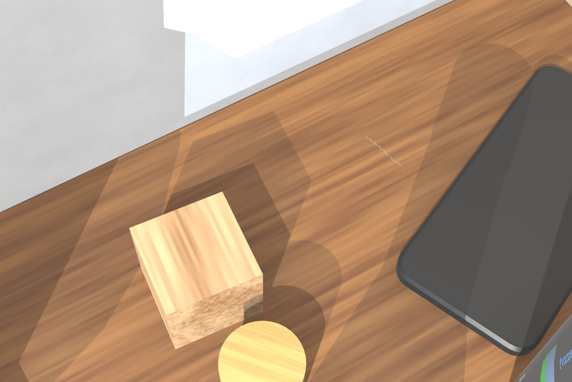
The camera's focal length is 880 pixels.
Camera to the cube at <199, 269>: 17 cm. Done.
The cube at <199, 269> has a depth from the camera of 17 cm.
